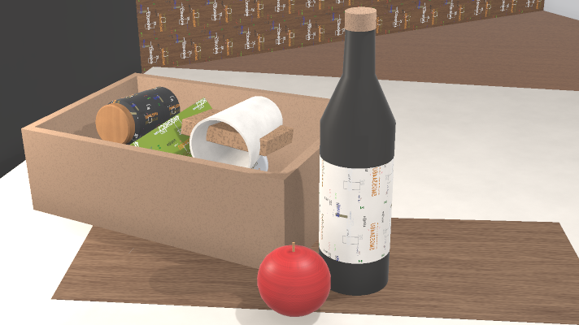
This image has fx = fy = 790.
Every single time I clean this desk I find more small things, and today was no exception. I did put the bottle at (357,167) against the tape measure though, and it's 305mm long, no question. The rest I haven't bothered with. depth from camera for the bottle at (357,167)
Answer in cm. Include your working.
Physical size ≈ 30.5 cm (from the question)
Edge pixels: (356, 295), (358, 7)
Size in the image = √((358 - 356)² + (295 - 7)²) = 288 px
Distance from the camera = focal length · physical size / size in the image = 790 · 30.5 / 288 = 83.7 cm
